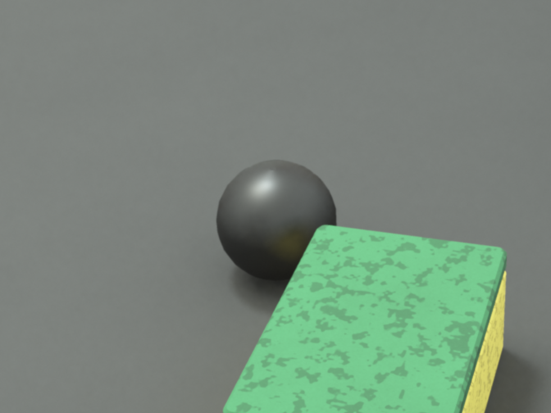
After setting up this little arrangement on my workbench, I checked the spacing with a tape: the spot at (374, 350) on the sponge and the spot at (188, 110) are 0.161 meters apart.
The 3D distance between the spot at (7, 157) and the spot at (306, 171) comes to 0.109 meters.
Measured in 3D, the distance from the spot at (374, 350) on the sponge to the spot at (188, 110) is 0.161 meters.
